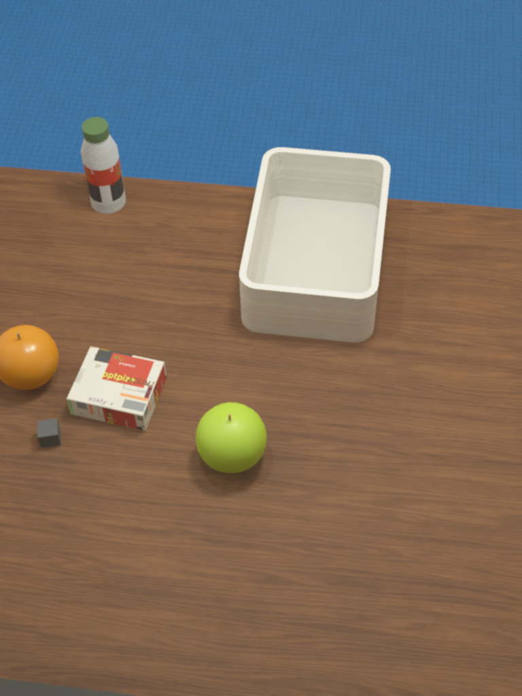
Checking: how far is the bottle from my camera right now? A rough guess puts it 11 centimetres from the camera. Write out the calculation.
Real size ≈ 4.2 cm
Edges: (83, 168), (119, 162)
Size in pixels = √((119 - 83)² + (168 - 162)²) = 36 px
Focal length ≈ 1110 px
Distance from the camera = focal length × real size / size in pixels = 1110 × 4.2 / 36 = 129.5 cm
